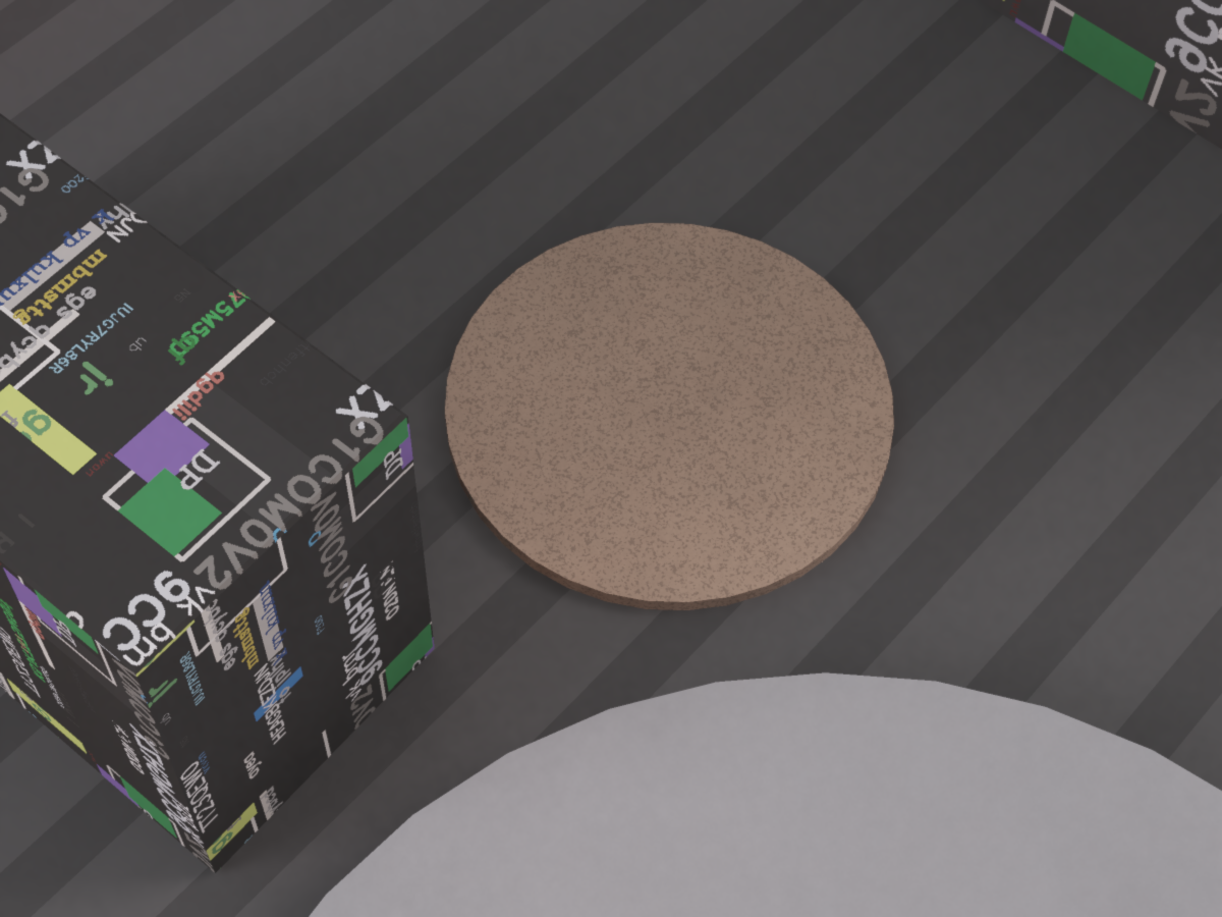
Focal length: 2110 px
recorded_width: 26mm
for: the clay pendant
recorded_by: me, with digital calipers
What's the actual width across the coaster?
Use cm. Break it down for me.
Distance from the camera ≈ 48.5 cm
Opposite edges: (445, 416), (892, 416)
Apparent span = 892 − 445 = 447 px
True span = distance from the camera × apparent span / focal length = 48.5 × 447 / 2110 = 10.3 cm
